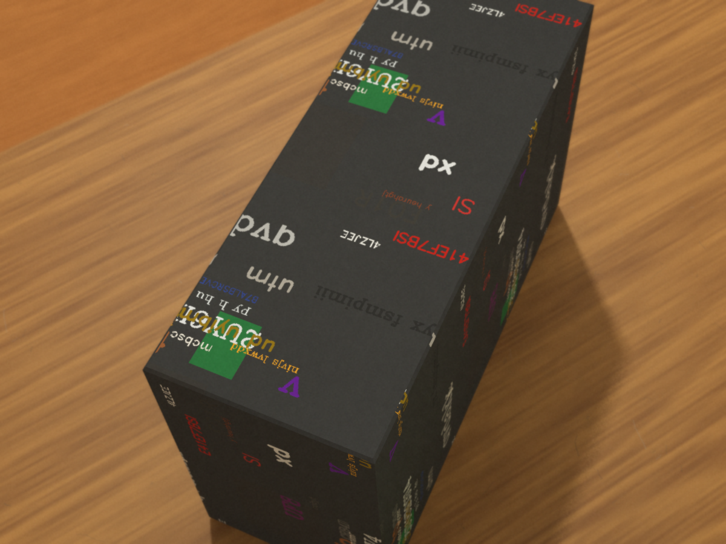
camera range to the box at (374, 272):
263 millimeters.
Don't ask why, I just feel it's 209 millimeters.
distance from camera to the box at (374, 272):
263 millimeters.
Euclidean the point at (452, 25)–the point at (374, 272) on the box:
89 millimeters.
